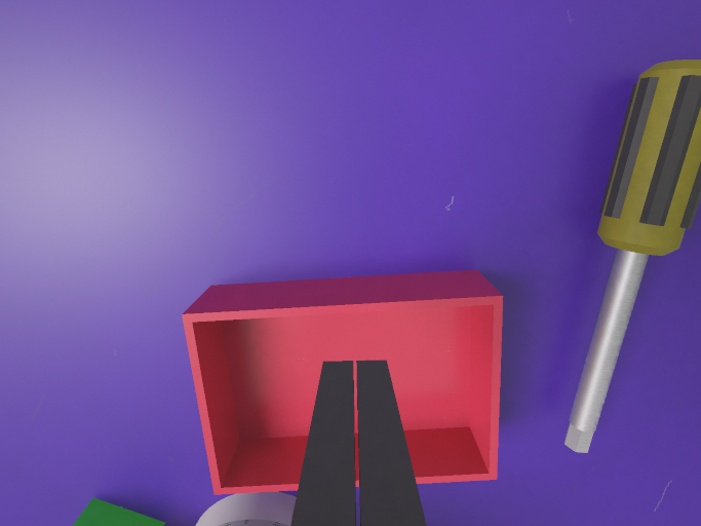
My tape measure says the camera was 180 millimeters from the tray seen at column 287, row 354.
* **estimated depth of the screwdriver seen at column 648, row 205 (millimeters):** 140
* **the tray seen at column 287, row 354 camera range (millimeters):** 180
